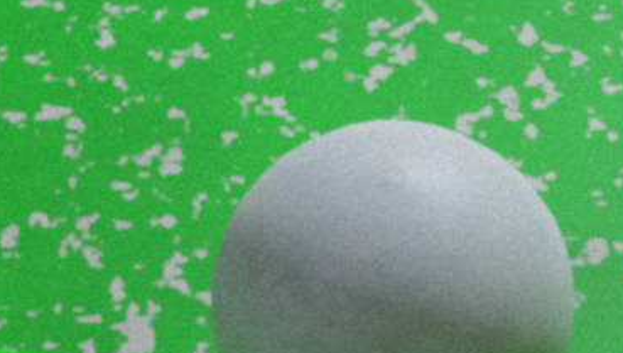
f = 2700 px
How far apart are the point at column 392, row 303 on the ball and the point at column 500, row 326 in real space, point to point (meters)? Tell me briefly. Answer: Looks like 0.014 meters.
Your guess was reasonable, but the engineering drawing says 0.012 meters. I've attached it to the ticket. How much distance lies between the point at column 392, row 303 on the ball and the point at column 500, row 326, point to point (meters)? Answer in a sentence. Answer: It's 0.012 meters, as stated.
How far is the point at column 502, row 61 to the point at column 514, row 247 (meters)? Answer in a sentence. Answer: It comes to 0.074 meters.
